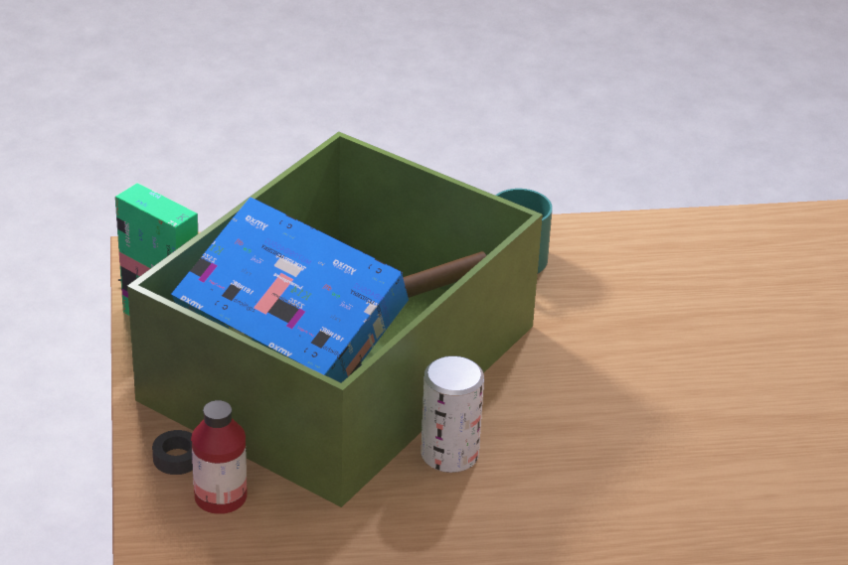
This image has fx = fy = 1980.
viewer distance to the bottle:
212 centimetres.
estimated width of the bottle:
6 centimetres.
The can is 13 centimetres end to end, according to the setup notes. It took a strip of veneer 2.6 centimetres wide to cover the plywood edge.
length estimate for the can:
13 centimetres.
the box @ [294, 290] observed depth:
216 centimetres.
